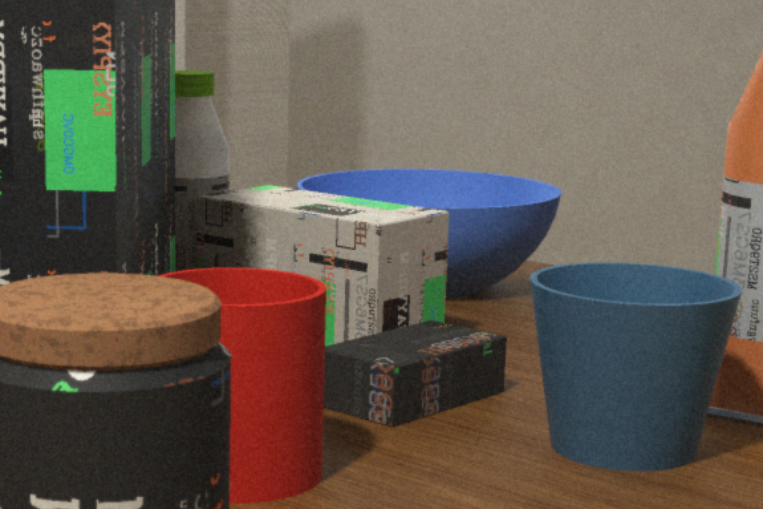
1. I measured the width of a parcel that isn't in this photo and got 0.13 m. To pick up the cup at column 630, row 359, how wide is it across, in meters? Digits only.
0.076
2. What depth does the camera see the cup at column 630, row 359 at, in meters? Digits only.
0.663
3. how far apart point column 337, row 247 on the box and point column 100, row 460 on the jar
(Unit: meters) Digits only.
0.387
